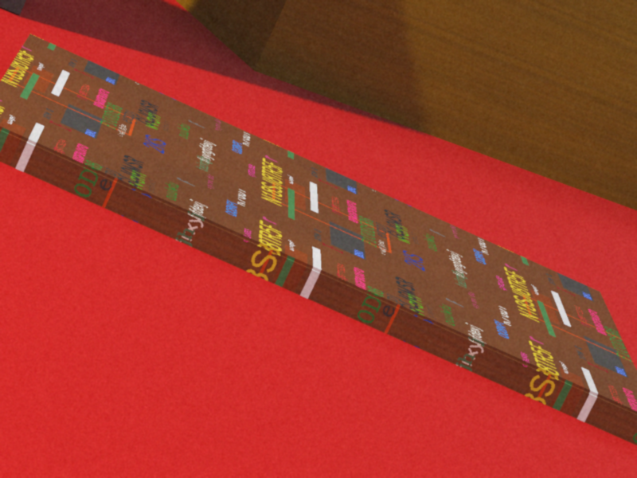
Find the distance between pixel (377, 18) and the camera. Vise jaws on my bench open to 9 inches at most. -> Maybe 46 inches.
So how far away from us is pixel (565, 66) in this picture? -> The depth is 48 inches.
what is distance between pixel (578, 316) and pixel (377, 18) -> ~12 inches
